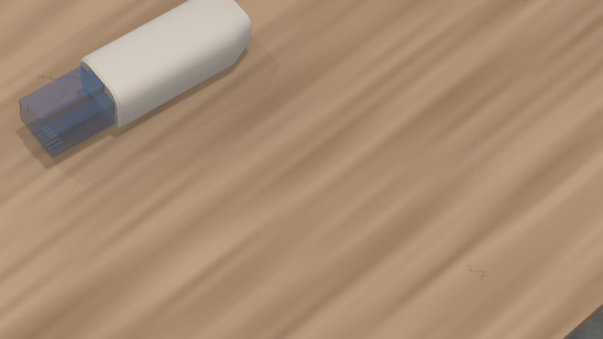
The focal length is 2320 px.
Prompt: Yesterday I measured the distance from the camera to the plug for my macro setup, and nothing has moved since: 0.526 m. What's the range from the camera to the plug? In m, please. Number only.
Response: 0.526

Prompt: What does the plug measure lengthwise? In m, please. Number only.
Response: 0.057

